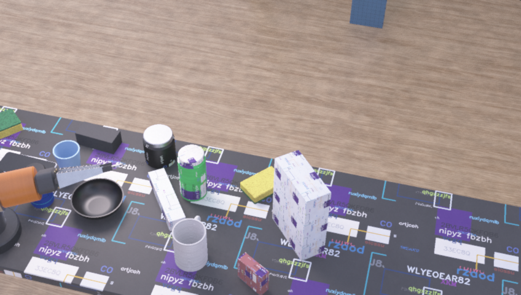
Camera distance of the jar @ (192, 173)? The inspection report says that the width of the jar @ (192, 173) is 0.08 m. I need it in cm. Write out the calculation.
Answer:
Actual size ≈ 8.0 cm (your figure)
Edges: (179, 174), (206, 172)
Size in pixels = √((206 − 179)² + (174 − 172)²) = 27 px
Focal length ≈ 750 px
Depth = focal length × actual size / size in pixels = 750 × 8.0 / 27 = 222.2 cm
